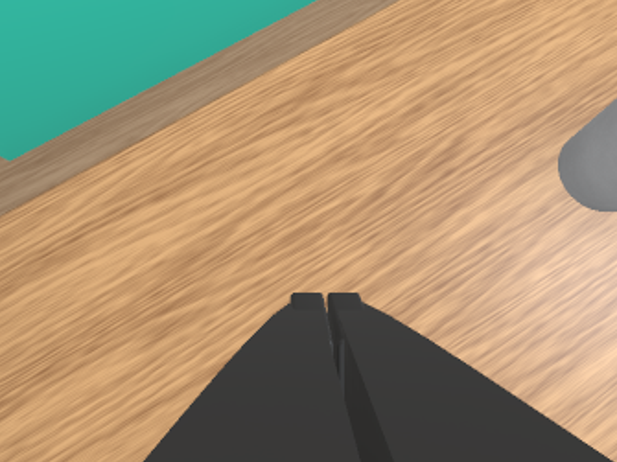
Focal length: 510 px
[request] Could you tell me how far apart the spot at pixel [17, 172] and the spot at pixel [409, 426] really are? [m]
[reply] ~1.023 m
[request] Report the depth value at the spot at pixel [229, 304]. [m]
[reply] ~0.295 m
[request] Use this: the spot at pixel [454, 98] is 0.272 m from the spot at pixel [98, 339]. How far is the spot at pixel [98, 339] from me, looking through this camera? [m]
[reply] ~0.308 m
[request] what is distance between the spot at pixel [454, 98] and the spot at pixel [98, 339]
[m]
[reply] 0.272 m
